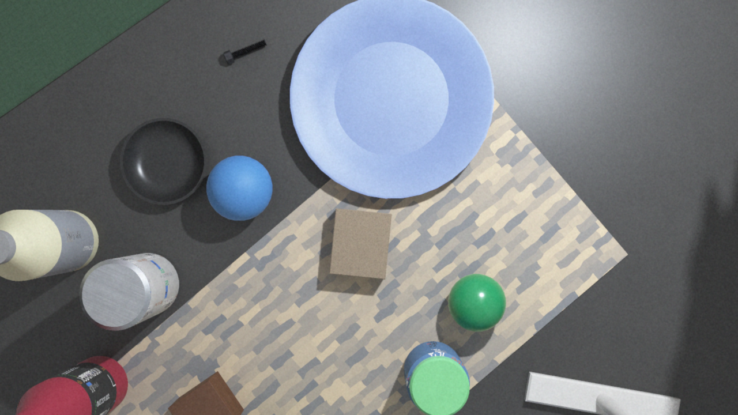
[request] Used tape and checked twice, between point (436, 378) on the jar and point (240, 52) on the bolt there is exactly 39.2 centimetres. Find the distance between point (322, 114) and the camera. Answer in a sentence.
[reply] The depth is 87.5 centimetres.
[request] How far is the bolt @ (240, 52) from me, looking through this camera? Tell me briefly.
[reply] Depth: 87.8 centimetres.
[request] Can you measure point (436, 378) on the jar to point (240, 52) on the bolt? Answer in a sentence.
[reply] It's 39.2 centimetres.
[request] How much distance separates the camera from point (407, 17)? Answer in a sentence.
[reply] The depth is 87 centimetres.
